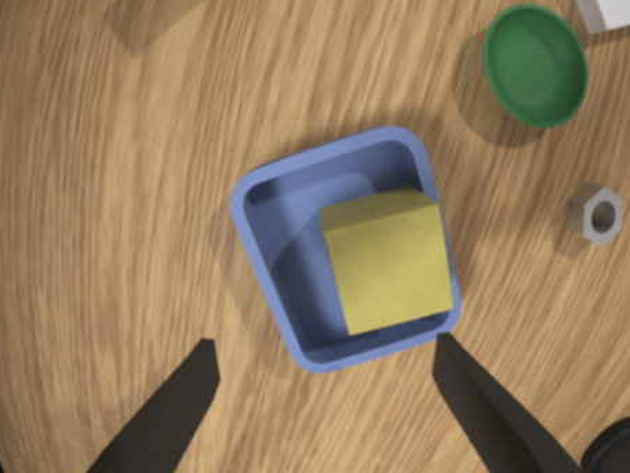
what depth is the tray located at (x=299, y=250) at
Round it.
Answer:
25 centimeters
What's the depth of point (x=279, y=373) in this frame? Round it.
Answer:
28 centimeters
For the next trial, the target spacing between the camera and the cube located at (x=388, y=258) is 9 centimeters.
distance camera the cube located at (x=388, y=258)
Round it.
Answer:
19 centimeters
